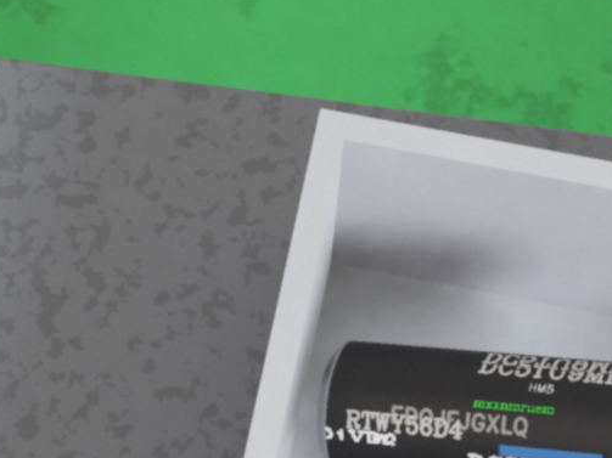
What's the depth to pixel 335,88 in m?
1.877m

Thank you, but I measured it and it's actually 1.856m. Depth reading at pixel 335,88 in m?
1.856m

